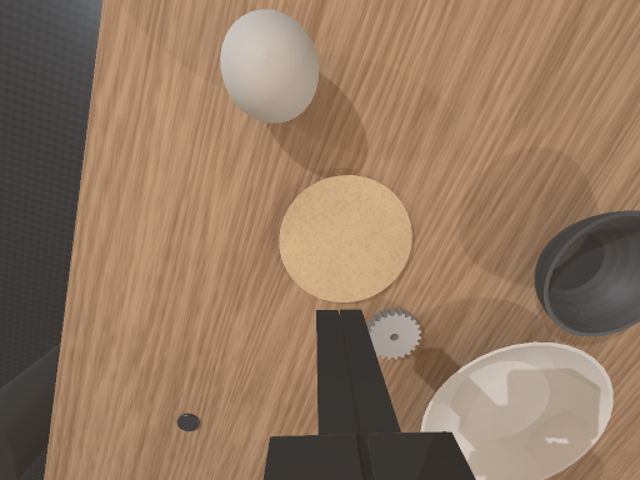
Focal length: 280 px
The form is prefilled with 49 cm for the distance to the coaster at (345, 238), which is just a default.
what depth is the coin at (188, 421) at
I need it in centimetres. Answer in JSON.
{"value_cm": 25}
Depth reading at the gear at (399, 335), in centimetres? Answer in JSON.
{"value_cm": 22}
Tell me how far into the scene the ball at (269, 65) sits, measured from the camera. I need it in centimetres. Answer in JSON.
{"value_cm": 13}
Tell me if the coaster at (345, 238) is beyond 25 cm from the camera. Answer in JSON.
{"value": false}
